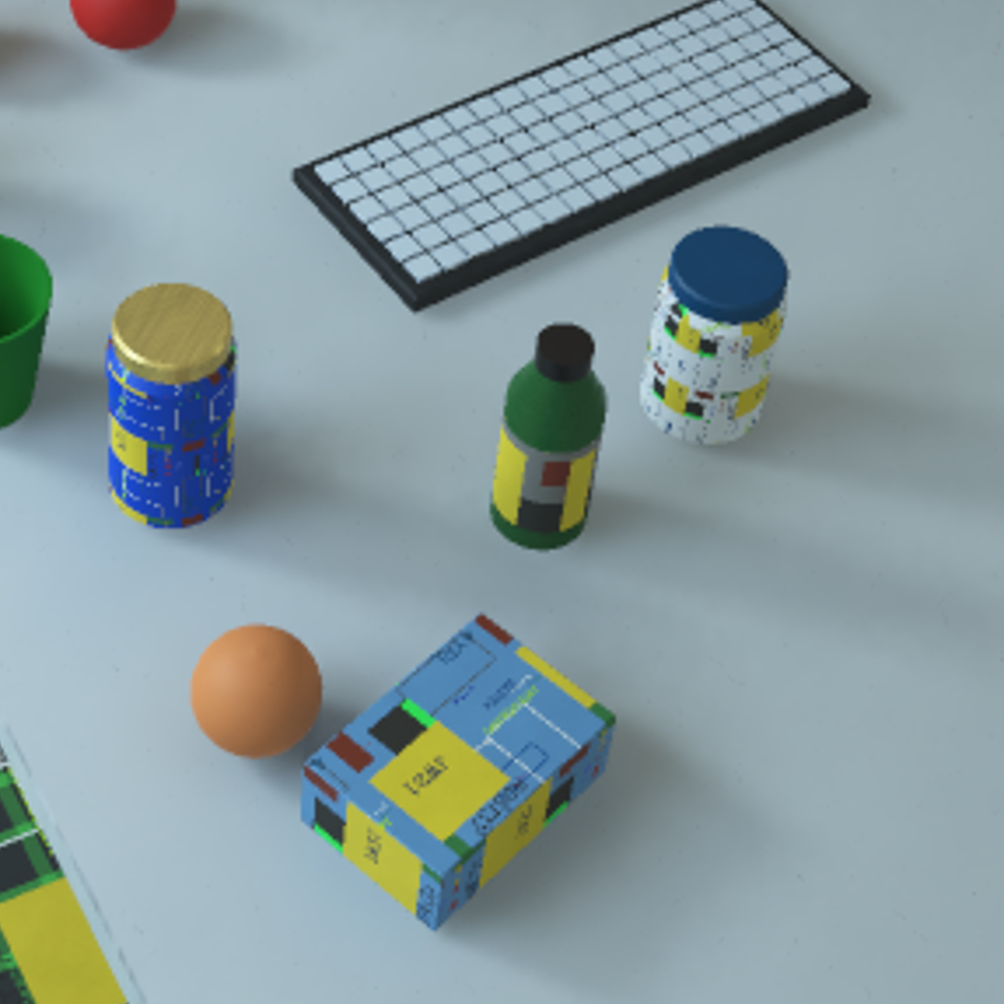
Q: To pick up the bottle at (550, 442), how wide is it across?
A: ~0.05 meters.
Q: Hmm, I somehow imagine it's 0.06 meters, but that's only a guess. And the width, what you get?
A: ~0.05 meters.
